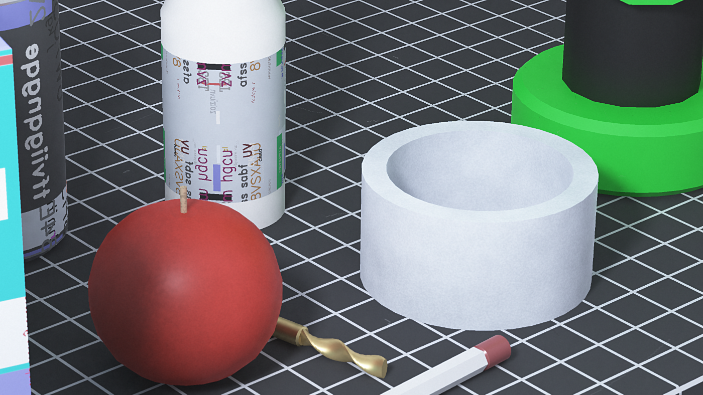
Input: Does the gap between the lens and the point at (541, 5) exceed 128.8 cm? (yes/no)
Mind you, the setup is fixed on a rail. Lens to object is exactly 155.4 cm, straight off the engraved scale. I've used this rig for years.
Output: Yes.
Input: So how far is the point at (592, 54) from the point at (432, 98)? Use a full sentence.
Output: Taking depth into account, the point at (592, 54) and the point at (432, 98) are 14.7 cm apart.
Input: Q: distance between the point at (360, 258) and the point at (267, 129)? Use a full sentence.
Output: The vector from the point at (360, 258) to the point at (267, 129) has a length of 8.5 cm.
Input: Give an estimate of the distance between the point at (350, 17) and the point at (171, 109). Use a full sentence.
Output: The segment joining the point at (350, 17) and the point at (171, 109) has a length of 32.1 cm.
